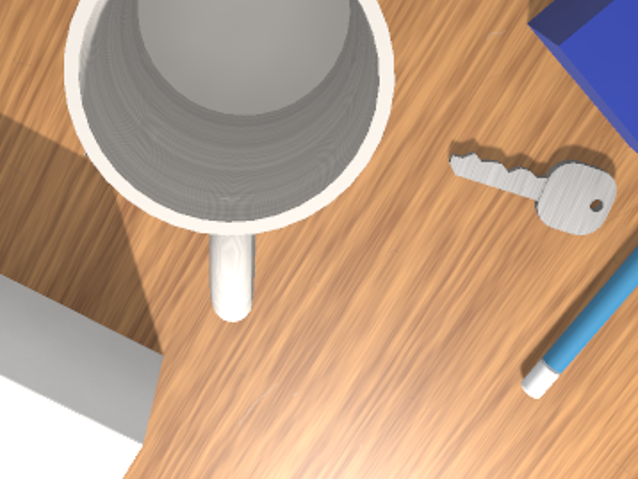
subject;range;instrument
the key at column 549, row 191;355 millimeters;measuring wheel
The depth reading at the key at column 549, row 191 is 355 millimeters.
